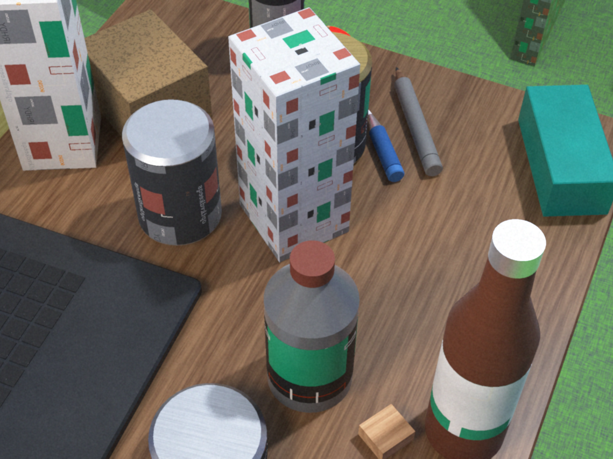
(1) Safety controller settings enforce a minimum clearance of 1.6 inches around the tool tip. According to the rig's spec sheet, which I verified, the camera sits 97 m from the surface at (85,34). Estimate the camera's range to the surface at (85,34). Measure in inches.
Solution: It looks closer to 96.7 inches, so I'd double-check that 97 m.
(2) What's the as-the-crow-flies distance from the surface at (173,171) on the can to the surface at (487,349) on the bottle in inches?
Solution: 11.6 inches.
